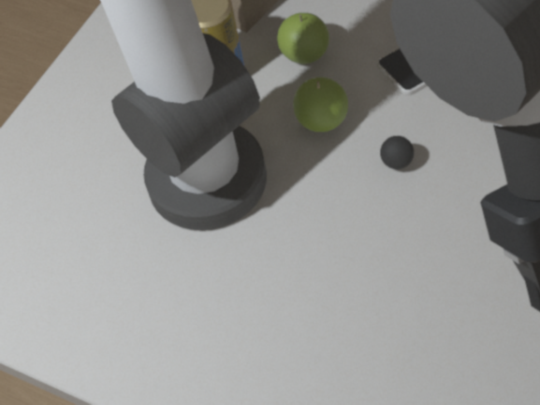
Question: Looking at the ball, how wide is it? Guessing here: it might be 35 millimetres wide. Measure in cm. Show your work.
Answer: Distance ~ 117.1 cm
Edge pixels: (380, 152), (414, 152)
Apparent size = 414 - 380 = 34 px
Focal length ~ 1020 px
True size = distance * apparent size / focal length = 117.1 * 34 / 1020 = 3.9 cm
